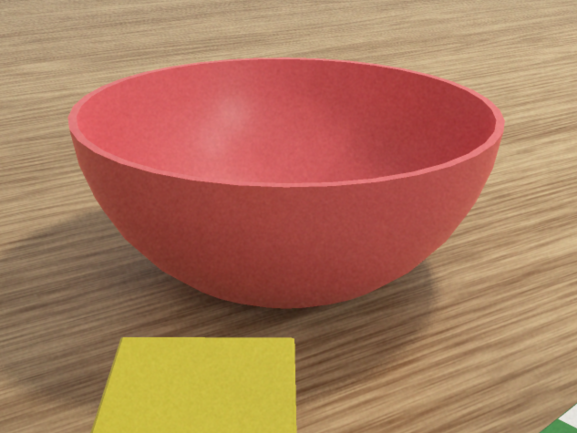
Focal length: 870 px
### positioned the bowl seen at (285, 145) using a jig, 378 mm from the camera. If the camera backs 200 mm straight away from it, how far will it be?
578 mm

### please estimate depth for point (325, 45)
Roughly 683 mm

